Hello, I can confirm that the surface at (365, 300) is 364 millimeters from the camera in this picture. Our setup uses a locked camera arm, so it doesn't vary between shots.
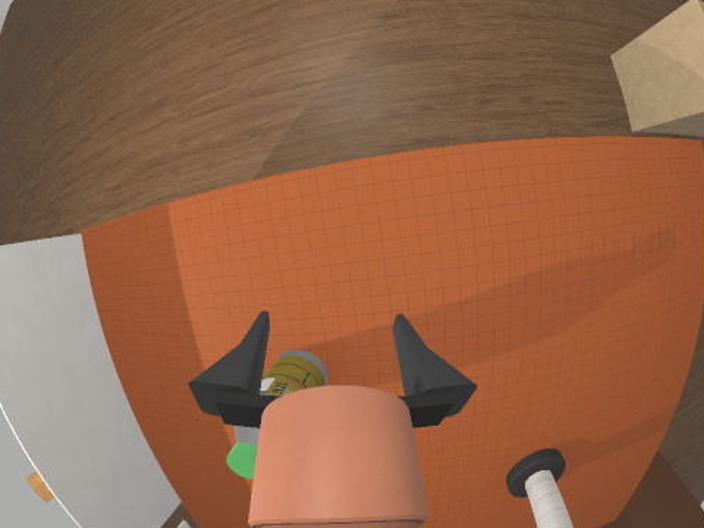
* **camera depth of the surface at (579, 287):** 325 millimeters
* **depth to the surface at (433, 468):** 401 millimeters
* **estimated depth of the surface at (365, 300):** 364 millimeters
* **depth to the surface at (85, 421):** 477 millimeters
